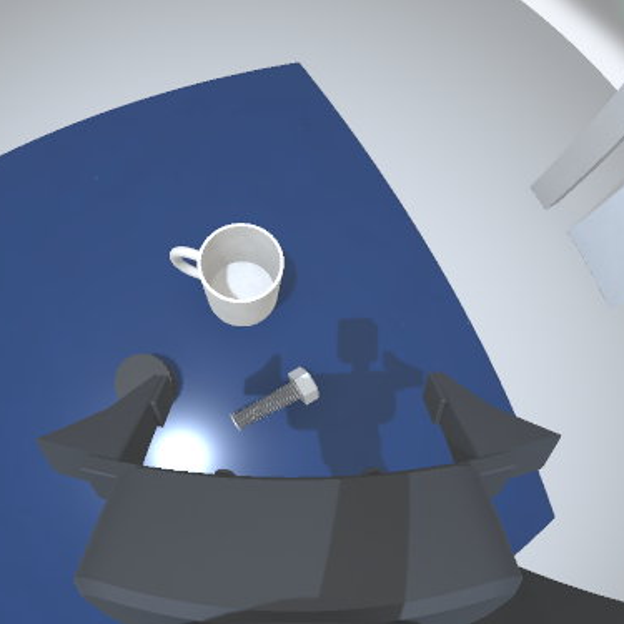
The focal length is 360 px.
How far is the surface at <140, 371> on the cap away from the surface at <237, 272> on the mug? 148 mm.
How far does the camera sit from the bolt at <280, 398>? 339 mm.
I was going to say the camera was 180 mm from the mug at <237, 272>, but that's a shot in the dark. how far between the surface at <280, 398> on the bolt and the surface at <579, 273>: 1810 mm.
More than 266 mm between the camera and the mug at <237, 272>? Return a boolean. True
